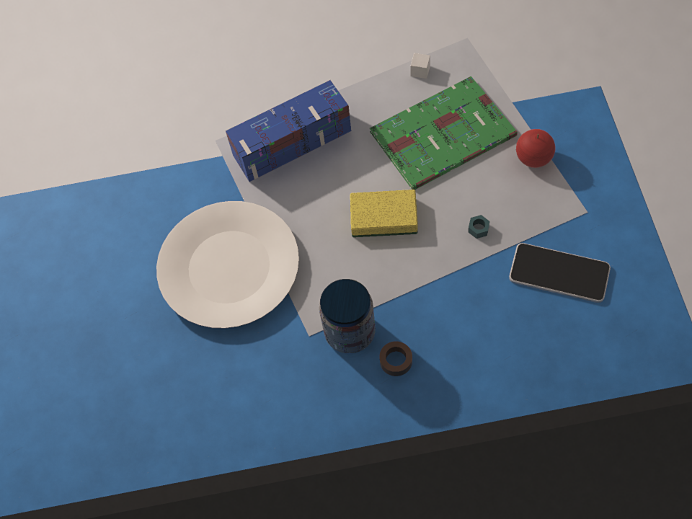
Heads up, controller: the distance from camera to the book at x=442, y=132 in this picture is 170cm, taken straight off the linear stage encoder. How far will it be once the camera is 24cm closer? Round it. That comes to 146cm.
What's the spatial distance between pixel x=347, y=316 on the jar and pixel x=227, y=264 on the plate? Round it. Straight line: 28cm.
